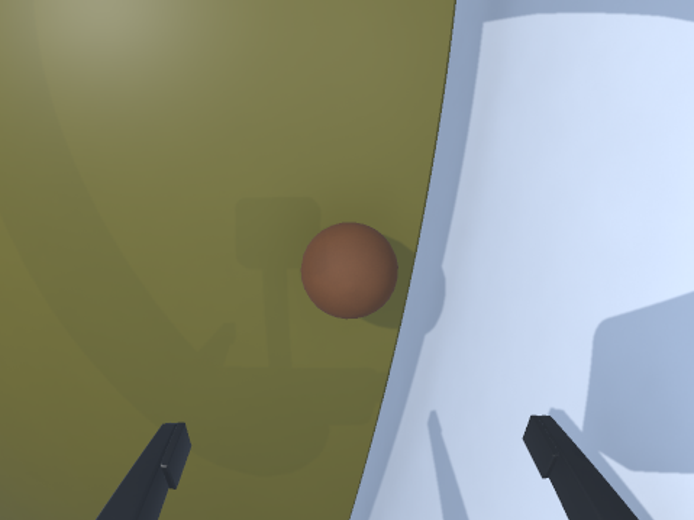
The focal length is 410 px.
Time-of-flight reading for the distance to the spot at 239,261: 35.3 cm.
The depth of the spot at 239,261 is 35.3 cm.
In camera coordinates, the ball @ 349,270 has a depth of 28.2 cm.
